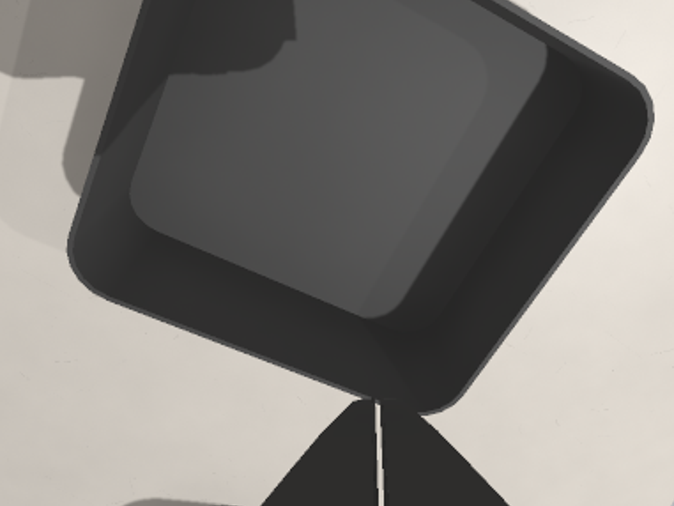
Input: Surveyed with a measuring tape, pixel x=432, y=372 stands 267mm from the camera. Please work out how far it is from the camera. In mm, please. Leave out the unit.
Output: 267
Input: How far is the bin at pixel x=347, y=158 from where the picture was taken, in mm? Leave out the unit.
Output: 259
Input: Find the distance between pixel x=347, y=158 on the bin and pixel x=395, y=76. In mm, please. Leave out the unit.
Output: 41
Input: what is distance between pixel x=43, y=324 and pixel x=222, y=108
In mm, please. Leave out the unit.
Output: 154
